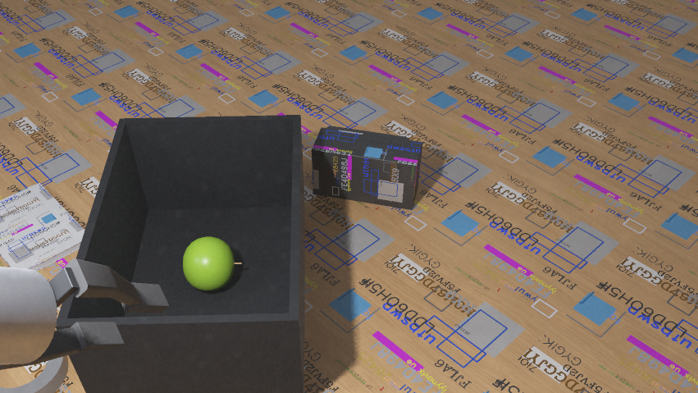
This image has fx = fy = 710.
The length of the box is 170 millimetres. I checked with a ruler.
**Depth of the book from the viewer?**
~1105 millimetres

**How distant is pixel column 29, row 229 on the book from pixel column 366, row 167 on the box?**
~534 millimetres

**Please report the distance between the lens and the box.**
~1108 millimetres

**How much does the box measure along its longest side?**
170 millimetres

